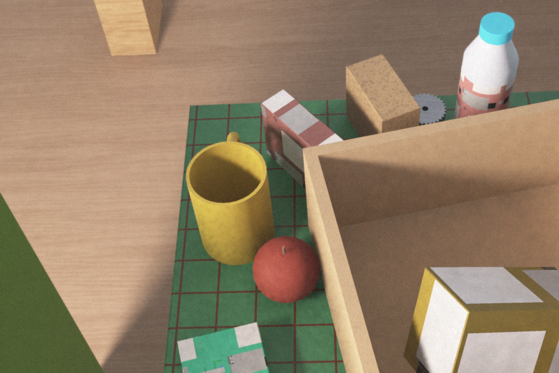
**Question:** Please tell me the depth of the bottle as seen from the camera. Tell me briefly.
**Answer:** The camera is separated from the bottle by 77.2 cm.

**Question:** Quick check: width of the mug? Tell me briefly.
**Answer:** For the mug, the width is 6.9 cm.

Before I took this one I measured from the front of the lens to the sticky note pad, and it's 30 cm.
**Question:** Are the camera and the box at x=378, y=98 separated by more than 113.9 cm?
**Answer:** no

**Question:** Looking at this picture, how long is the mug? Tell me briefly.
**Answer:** The span of the mug along its longest direction is 11.9 cm.

